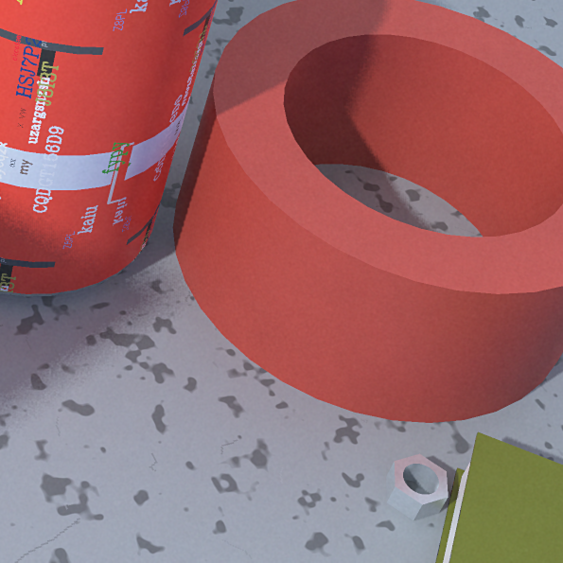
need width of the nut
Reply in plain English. The span of the nut from edge to edge is 0.014 meters.
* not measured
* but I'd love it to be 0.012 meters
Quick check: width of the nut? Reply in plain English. Measured across, the nut comes to 0.014 meters.
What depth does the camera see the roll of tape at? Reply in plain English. The camera sees the roll of tape at a depth of 0.343 meters.
